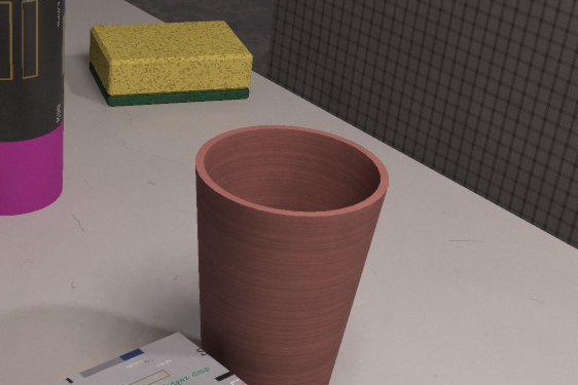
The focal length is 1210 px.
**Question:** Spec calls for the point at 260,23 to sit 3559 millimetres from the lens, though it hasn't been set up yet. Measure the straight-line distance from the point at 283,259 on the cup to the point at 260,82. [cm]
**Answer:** 35.4 centimetres

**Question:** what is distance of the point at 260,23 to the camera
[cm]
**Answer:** 295 centimetres

